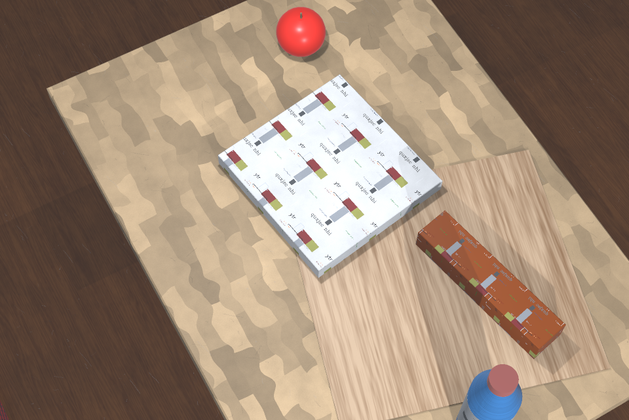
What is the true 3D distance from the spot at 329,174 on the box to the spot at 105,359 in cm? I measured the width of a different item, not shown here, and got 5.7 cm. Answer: About 79.8 cm.
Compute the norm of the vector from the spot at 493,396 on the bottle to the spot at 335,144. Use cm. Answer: About 41.5 cm.
